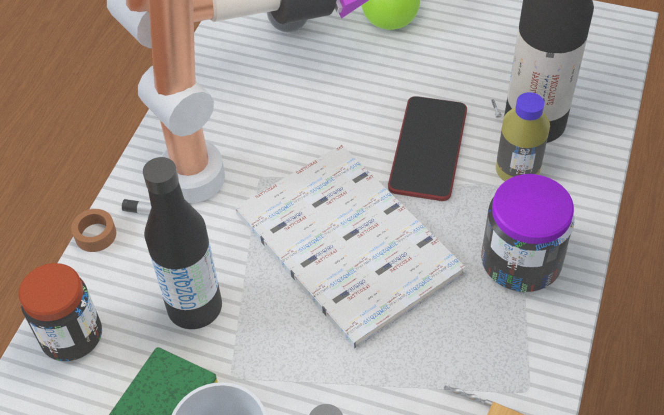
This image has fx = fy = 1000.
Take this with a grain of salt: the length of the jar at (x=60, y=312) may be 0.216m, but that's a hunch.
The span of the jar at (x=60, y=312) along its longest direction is 0.107m.
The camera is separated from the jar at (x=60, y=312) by 0.97m.
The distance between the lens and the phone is 1.193m.
